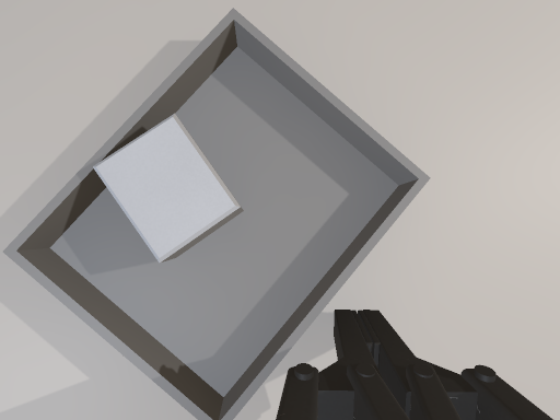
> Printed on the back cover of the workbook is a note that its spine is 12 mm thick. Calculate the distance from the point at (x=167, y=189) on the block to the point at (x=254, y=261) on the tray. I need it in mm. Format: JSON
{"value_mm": 42}
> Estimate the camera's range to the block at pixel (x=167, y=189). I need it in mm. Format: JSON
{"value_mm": 101}
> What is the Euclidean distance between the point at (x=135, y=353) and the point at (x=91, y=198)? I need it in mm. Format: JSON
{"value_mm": 57}
